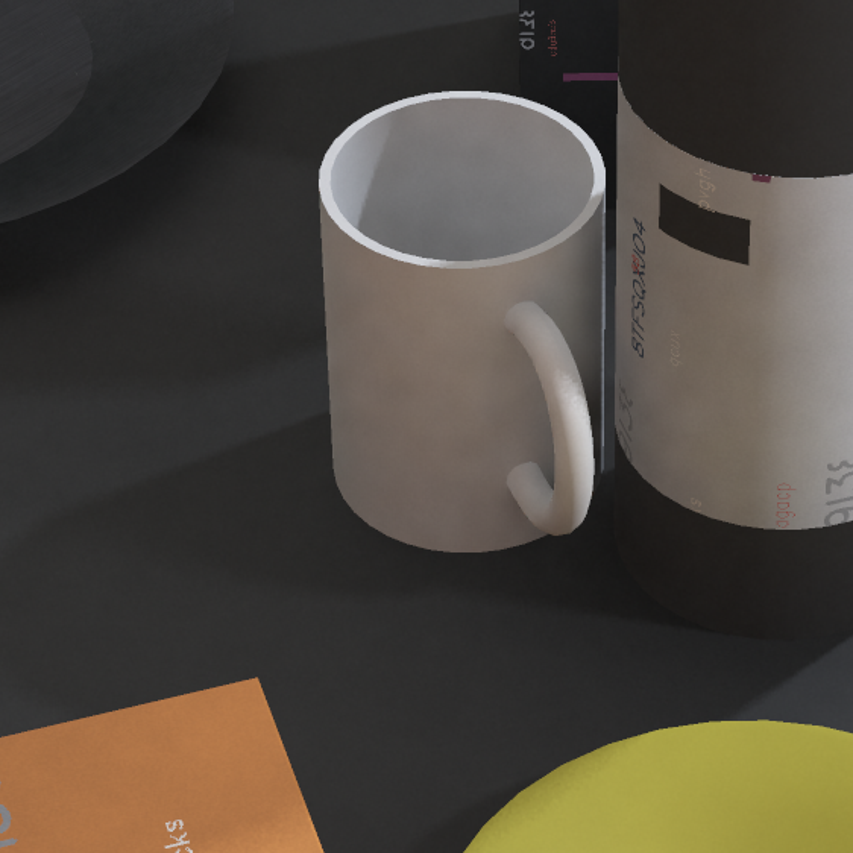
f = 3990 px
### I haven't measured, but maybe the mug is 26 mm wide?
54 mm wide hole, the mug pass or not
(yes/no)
No.

